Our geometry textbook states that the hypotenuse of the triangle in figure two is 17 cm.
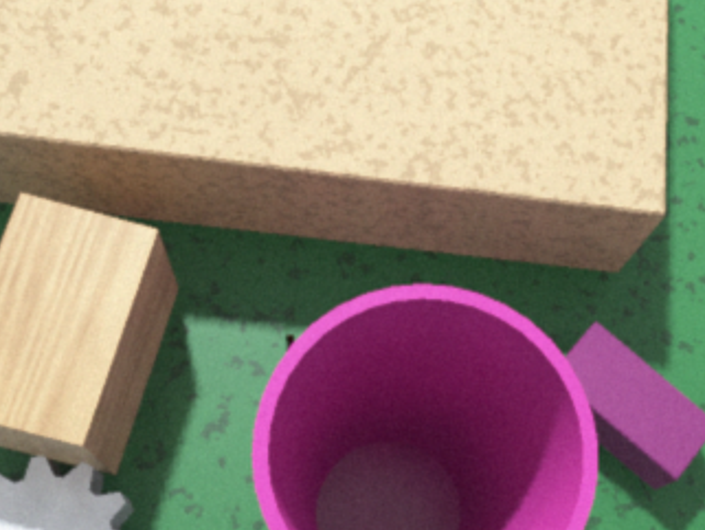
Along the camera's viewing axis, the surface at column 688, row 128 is 36.4 cm out.
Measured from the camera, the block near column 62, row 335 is 28 cm away.
